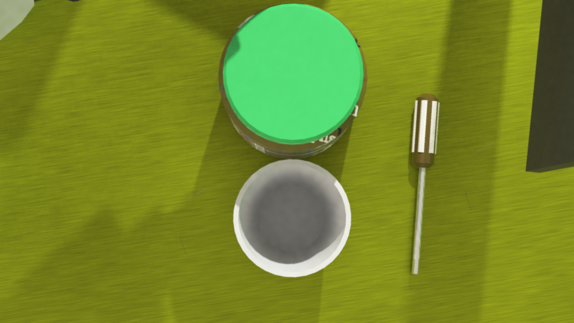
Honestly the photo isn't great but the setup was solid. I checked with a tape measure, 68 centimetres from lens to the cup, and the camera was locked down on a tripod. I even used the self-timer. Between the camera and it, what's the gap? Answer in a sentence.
In camera coordinates, the cup has a depth of 68 centimetres.

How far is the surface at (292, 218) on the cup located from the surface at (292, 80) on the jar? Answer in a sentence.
Measured point to point, the surface at (292, 218) on the cup and the surface at (292, 80) on the jar are 11.3 centimetres apart.

